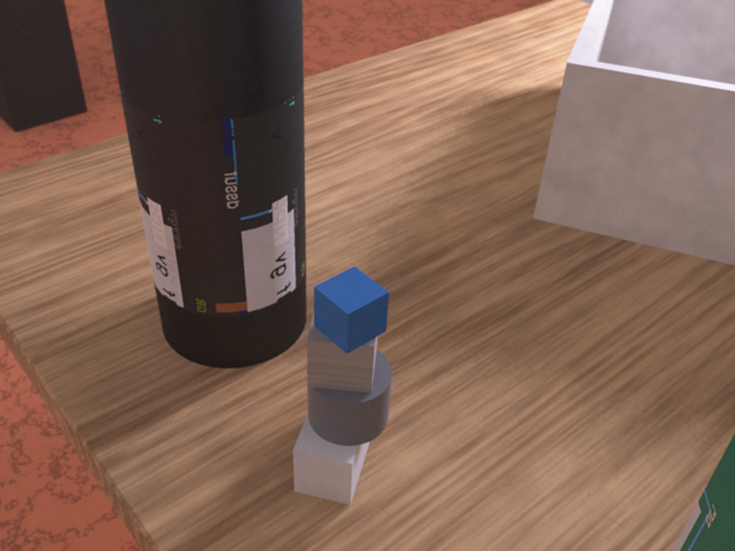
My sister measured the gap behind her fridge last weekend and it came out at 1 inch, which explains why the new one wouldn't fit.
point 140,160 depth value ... 14 inches
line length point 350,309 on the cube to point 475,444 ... 5.2 inches
